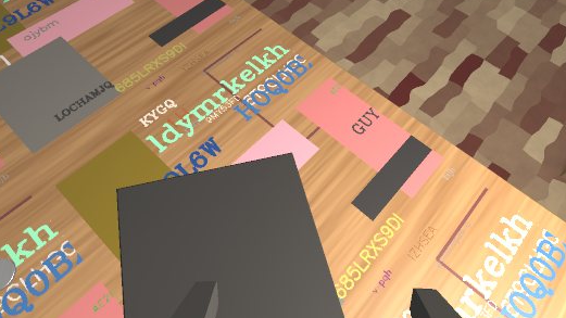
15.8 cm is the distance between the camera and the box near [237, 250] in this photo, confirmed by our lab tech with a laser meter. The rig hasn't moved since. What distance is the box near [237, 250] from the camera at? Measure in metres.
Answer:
0.158
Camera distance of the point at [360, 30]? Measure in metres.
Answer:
1.528
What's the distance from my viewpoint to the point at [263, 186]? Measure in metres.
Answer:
0.174
